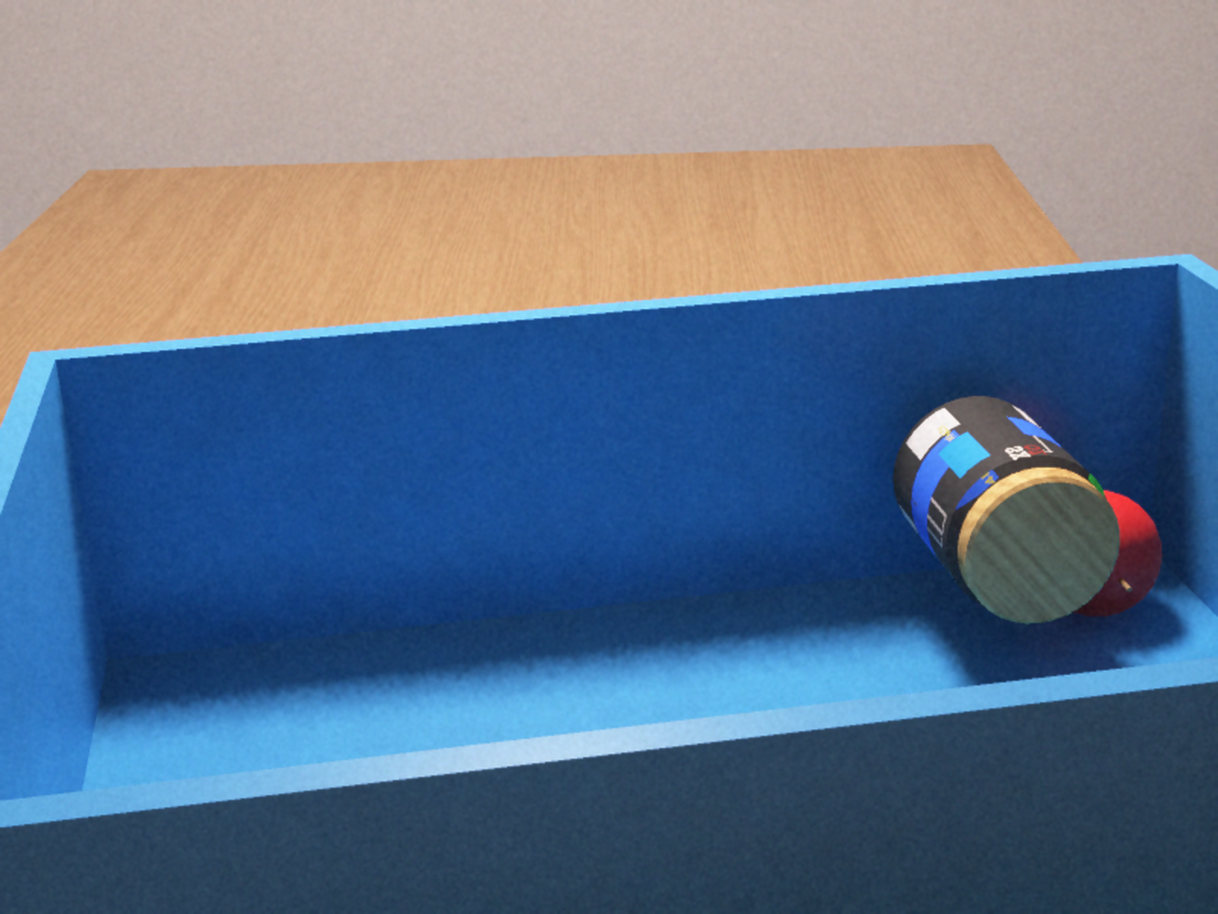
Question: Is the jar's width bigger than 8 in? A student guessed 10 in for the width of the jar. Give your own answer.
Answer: Nope.

